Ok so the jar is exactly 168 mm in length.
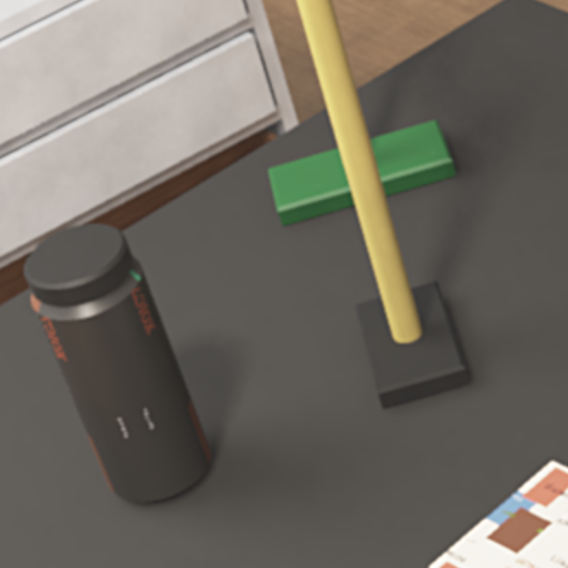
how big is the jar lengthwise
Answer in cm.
Using the given value, 16.8 cm.
